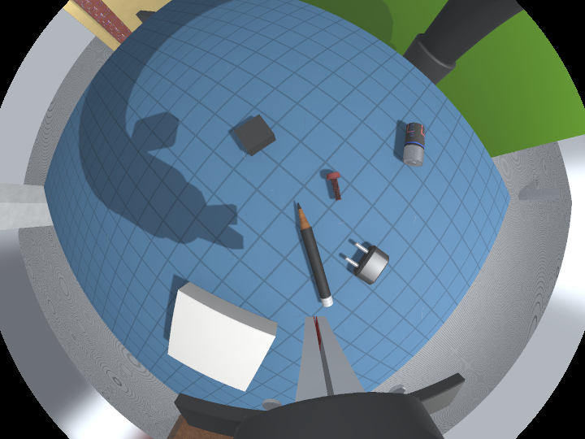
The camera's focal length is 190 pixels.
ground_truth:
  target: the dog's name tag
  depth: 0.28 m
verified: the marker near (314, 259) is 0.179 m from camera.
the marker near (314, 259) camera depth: 0.179 m
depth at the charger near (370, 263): 0.175 m
